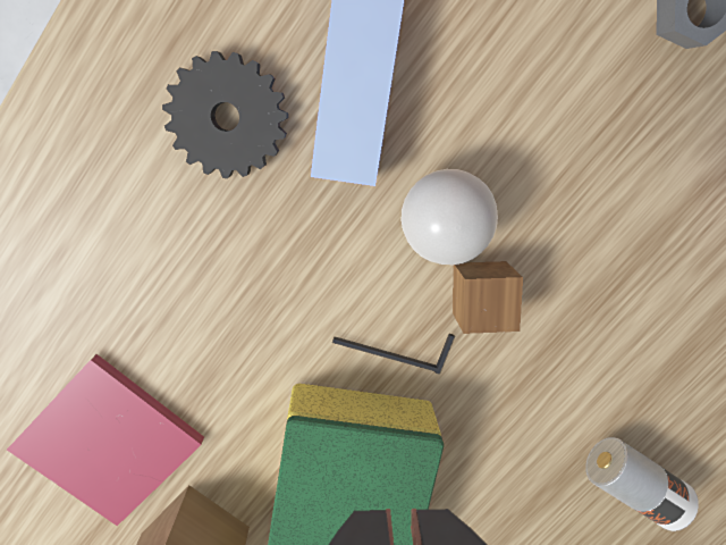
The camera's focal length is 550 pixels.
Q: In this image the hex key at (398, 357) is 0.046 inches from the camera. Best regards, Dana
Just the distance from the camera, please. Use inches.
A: 0.046 inches can't be right. It looks like about 10.5 inches.
